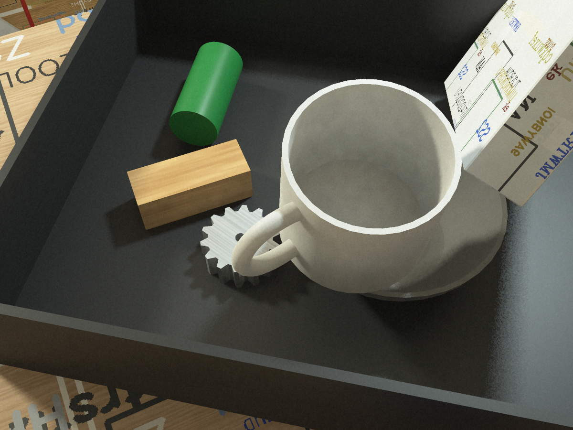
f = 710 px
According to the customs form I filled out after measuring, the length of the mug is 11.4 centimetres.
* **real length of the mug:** 11.4 centimetres.
